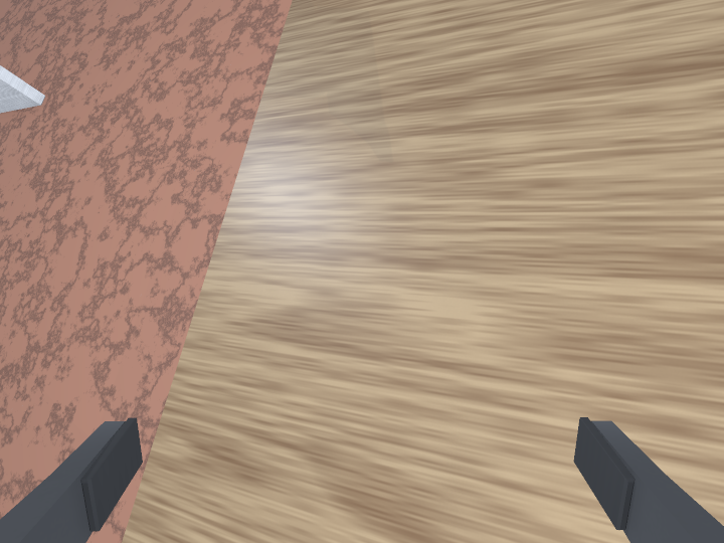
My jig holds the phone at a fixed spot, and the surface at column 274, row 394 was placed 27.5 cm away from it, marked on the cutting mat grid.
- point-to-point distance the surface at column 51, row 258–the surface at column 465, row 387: 174.5 cm
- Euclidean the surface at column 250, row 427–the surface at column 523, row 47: 25.2 cm
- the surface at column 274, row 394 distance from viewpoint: 27.5 cm
